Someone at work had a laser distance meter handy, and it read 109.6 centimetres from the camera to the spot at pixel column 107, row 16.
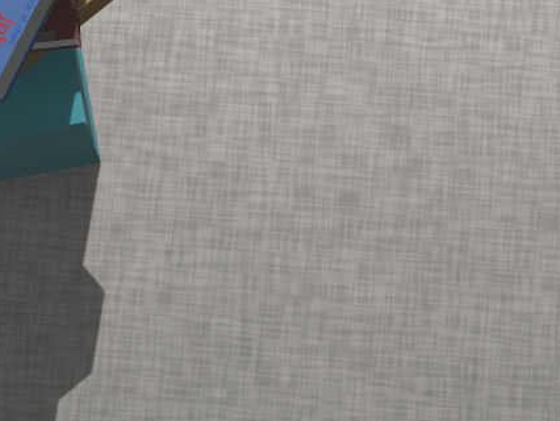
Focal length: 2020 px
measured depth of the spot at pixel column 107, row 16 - 109.6 centimetres.
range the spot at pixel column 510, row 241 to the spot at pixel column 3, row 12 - 29.6 centimetres.
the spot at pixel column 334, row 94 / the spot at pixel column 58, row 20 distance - 17.3 centimetres.
